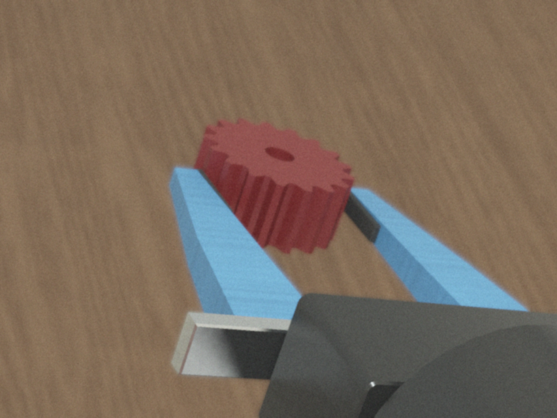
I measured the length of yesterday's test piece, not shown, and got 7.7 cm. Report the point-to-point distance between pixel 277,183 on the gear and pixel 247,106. 190.3 cm
